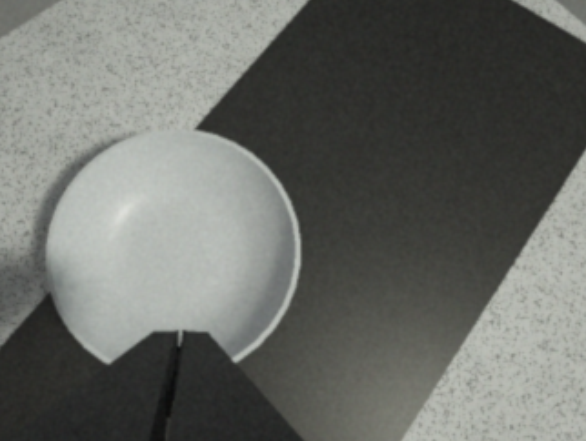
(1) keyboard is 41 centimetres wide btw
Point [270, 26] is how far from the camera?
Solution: 37.7 centimetres.
